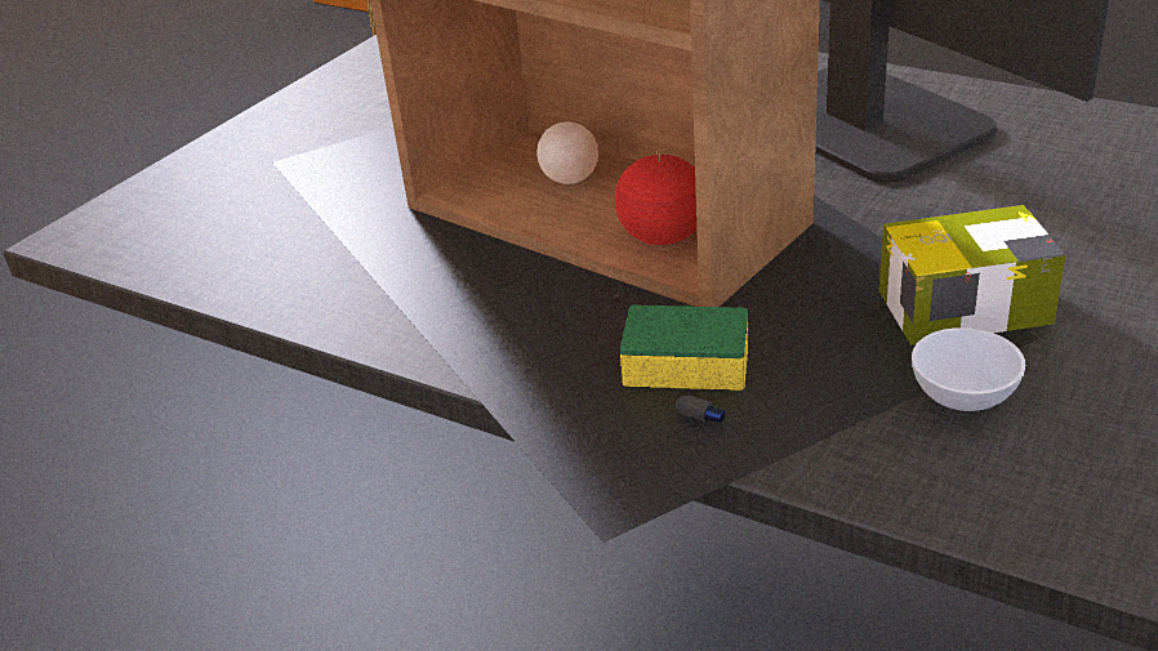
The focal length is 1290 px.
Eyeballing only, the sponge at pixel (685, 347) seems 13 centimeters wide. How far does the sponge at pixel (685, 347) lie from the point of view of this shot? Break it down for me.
Real span ~ 6.4 cm
Endpoints: (683, 387), (685, 307)
Span in pixels = sqrt((685 - 683)**2 + (387 - 307)**2) = 80 px
Distance = focal length * real span / span in pixels = 1290 * 6.4 / 80 = 103.2 cm
